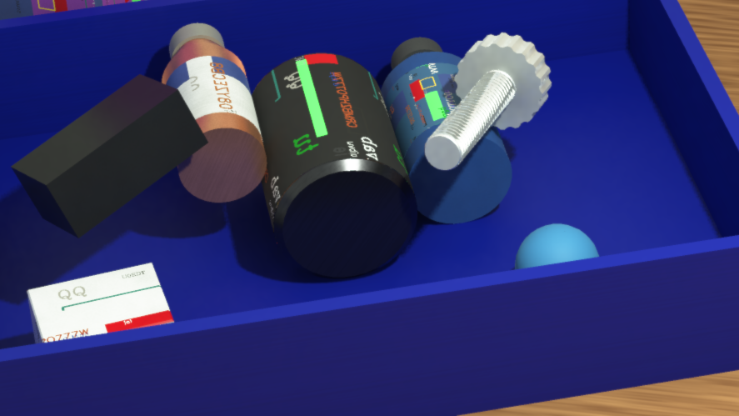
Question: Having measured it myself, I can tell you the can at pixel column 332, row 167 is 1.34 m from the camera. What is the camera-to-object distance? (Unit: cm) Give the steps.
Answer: Distance ≈ 134.0 cm (your figure)
No estimate is needed, so the answer is 134.0 cm.
